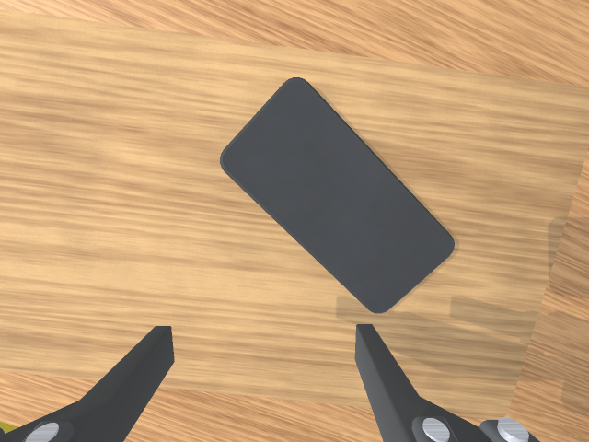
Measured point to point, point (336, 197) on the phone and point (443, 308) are 10.5cm apart.
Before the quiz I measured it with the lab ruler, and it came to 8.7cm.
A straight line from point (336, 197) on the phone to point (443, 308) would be 8.7cm long.
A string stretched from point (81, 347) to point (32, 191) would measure 8.8cm.
